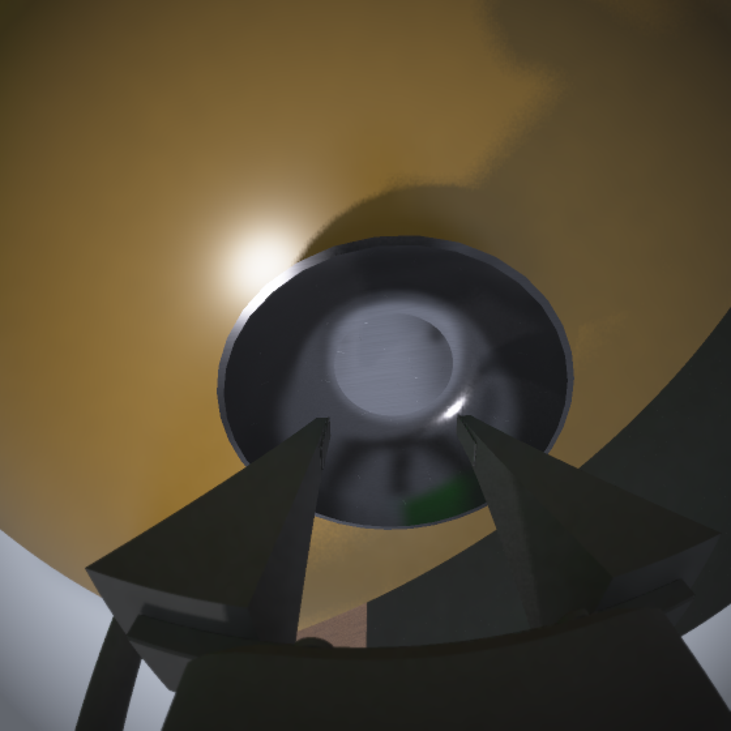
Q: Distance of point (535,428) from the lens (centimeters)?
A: 15.1
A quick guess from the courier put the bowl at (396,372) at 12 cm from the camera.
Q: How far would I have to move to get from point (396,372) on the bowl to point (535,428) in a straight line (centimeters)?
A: 7.3
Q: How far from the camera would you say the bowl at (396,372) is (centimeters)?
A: 17.6
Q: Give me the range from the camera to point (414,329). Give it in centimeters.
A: 16.4
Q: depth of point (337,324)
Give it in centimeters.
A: 16.3
